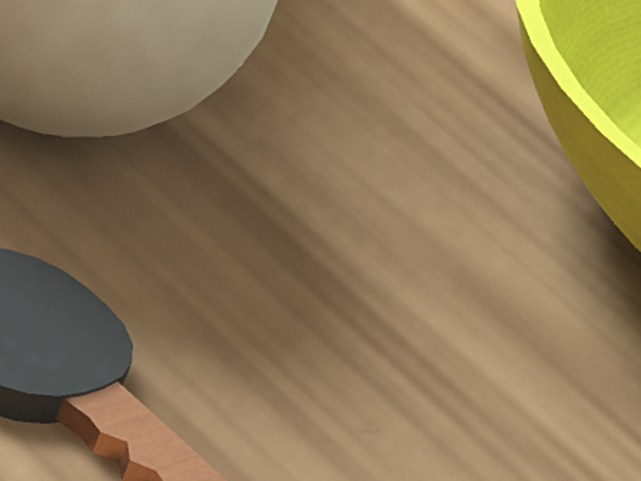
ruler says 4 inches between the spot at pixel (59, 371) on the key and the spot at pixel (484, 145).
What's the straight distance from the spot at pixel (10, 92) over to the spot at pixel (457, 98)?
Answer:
It comes to 3 inches.
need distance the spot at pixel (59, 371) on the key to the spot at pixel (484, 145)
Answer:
4 inches, going by the figure you gave.
